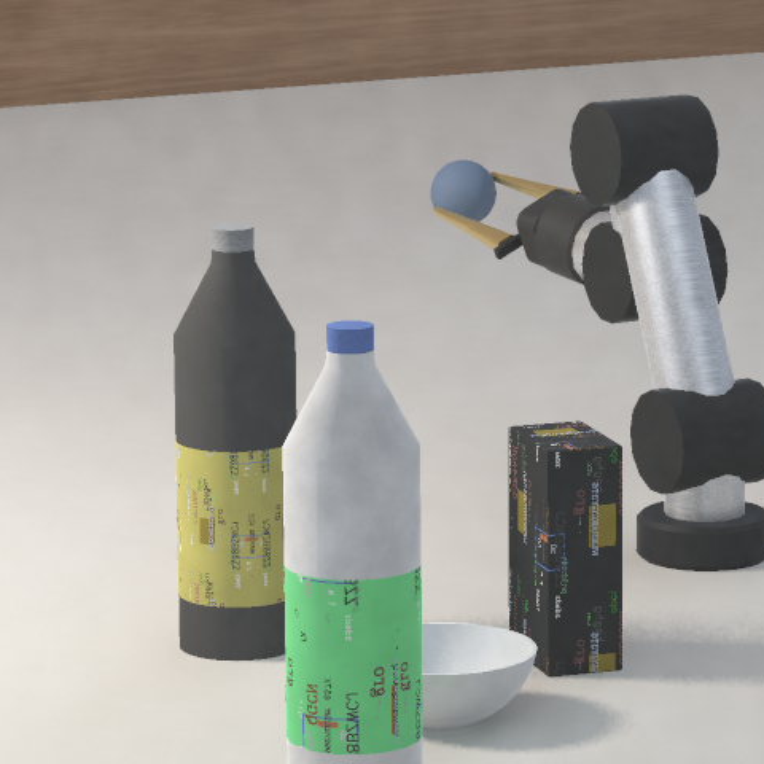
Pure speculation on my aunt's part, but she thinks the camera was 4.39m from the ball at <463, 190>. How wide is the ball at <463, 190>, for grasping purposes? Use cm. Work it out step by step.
Depth ≈ 369.9 cm
Endpoints: (435, 177), (496, 198)
Apparent size = √((496 − 435)² + (198 − 177)²) = 65 px
Focal length ≈ 4320 px
Actual size = depth × apparent size ÷ focal length = 369.9 × 65 ÷ 4320 = 5.6 cm
